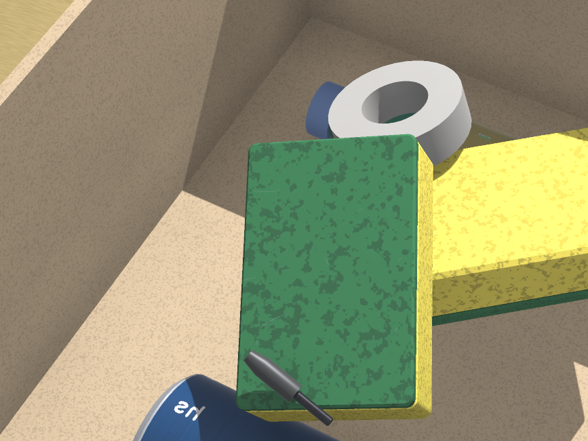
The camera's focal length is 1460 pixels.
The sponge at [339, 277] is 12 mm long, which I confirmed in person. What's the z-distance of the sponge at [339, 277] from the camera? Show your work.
12 mm can't be right, so I'll go by the picture.
Real size: about 11.6 cm
Edges: (333, 420), (335, 138)
Apparent size = sqrt((335 - 333)^2 + (420 - 138)^2) = 282 px
Distance from the camera = focal length * real size / apparent size = 1460 * 11.6 / 282 = 60.1 cm
